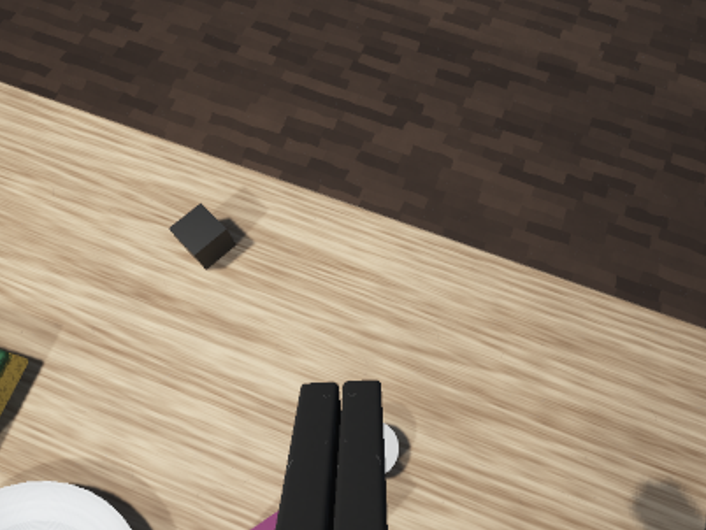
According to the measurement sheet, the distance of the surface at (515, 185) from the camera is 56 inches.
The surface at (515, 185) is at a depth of 56 inches.
